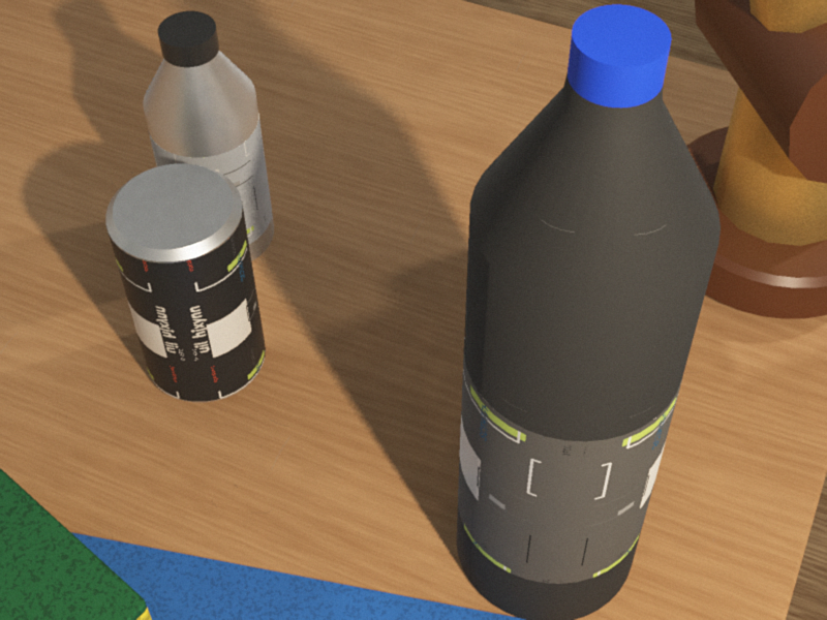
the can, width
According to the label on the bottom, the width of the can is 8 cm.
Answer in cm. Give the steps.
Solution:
Actual size ≈ 8.0 cm (given)
There's nothing to calculate: the width is 8.0 cm.
